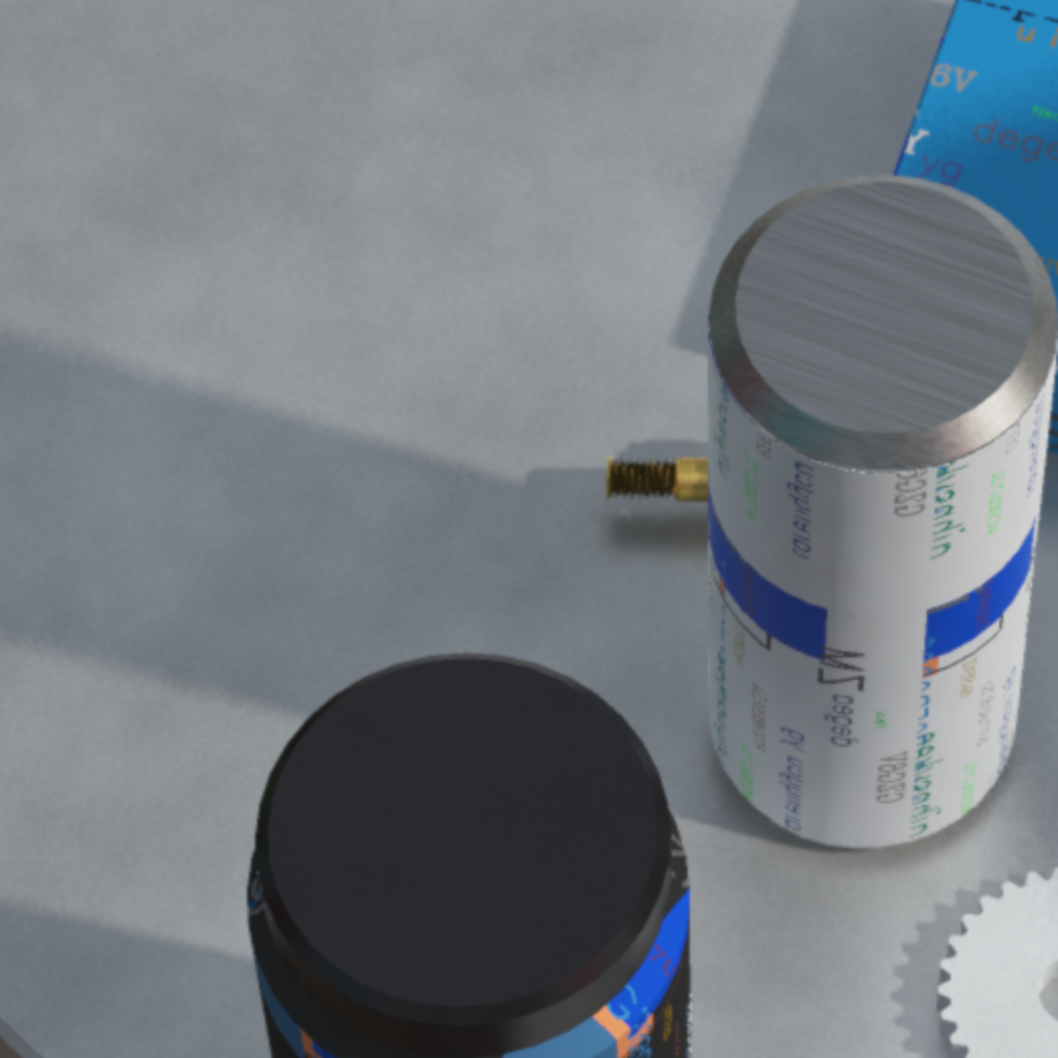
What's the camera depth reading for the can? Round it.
0.78 metres
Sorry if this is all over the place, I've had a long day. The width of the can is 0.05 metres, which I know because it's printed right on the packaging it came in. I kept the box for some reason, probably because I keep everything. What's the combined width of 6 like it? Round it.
0.3 metres
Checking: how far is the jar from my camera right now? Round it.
0.7 metres
